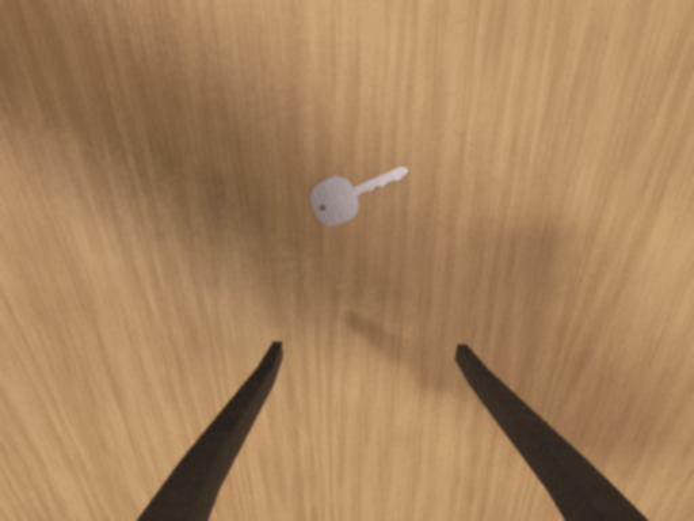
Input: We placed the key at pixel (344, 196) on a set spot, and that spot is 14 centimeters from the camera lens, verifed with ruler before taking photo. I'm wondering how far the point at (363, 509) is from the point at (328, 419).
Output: About 10.1 centimeters
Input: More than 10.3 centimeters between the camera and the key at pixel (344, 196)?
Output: Yes
